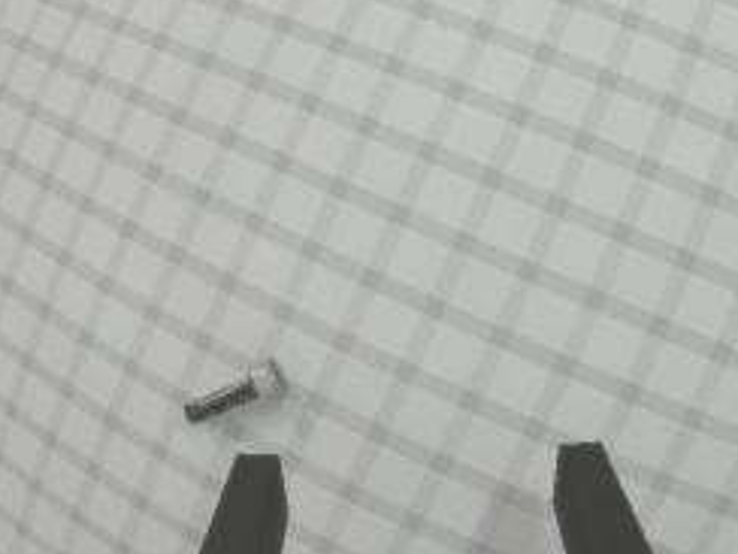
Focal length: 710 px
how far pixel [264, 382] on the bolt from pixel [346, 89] 65 millimeters
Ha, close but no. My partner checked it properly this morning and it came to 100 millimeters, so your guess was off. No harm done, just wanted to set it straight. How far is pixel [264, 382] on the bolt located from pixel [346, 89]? 100 millimeters
